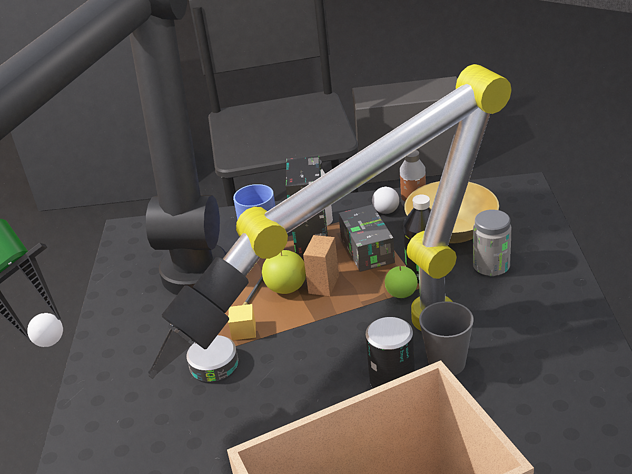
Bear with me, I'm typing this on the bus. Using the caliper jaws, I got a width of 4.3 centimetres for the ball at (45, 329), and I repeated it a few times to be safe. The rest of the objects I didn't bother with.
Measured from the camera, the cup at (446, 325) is 145.6 centimetres away.
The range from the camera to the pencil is 166 centimetres.
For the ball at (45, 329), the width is 4.3 centimetres.
